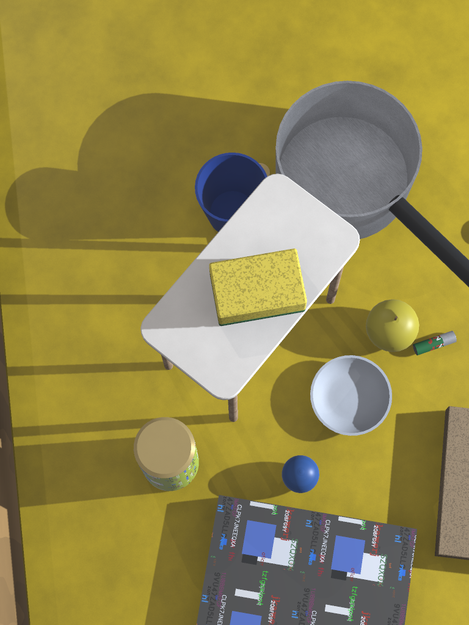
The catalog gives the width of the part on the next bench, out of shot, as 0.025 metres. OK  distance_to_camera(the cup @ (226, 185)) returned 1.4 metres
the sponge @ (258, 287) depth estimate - 1.2 metres
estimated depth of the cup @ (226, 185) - 1.4 metres
